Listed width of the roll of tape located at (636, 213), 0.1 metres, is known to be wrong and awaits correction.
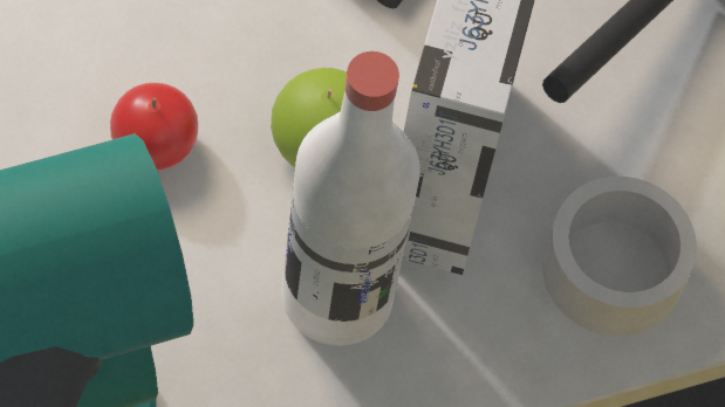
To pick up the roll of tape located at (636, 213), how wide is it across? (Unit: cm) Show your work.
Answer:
Distance ≈ 162.6 cm
Edge pixels: (550, 233), (688, 279)
Size in pixels = √((688 - 550)² + (279 - 233)²) = 145 px
Focal length ≈ 2430 px
Real size = distance · size in pixels / focal length = 162.6 · 145 / 2430 = 9.7 cm
